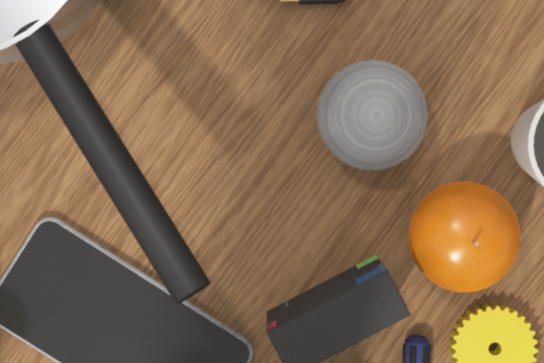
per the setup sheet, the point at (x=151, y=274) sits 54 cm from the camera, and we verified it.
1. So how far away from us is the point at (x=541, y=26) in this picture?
53.4 cm
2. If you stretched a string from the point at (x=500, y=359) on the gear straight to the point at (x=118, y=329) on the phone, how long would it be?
18.5 cm
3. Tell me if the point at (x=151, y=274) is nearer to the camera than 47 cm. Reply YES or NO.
NO
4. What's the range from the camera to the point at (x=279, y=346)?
48.5 cm
